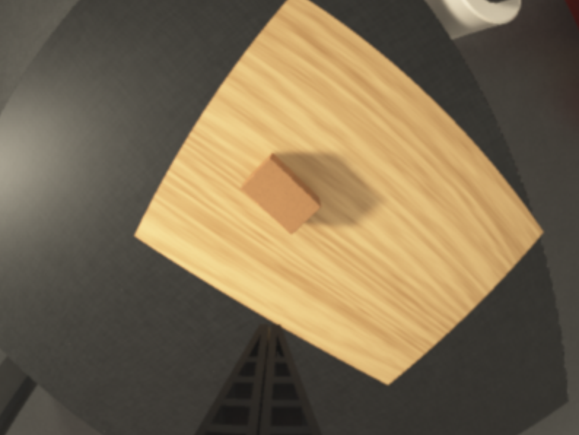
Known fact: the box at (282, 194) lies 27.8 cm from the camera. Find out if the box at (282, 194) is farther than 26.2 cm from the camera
yes

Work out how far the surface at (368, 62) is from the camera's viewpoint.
26.9 cm

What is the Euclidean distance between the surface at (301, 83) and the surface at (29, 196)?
32.4 cm

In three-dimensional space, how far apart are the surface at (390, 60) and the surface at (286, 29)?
9.3 cm

